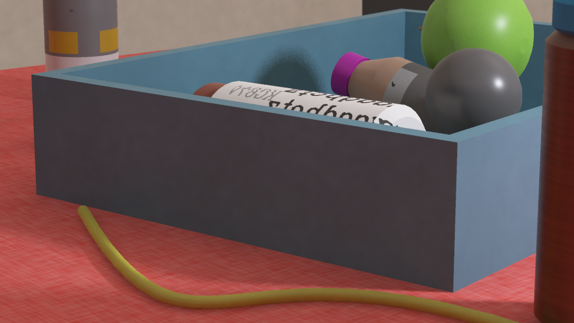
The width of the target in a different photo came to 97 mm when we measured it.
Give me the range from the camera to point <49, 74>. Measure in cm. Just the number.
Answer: 84.1
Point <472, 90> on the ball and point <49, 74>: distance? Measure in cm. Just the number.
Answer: 25.3
